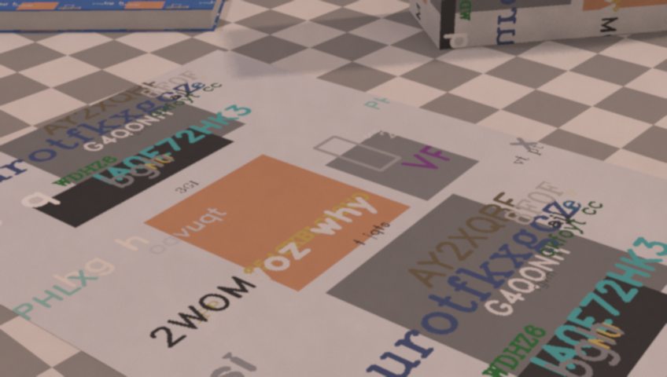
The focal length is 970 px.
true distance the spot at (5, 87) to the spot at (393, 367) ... 0.28 metres
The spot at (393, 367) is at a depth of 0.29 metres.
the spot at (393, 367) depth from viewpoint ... 0.29 metres
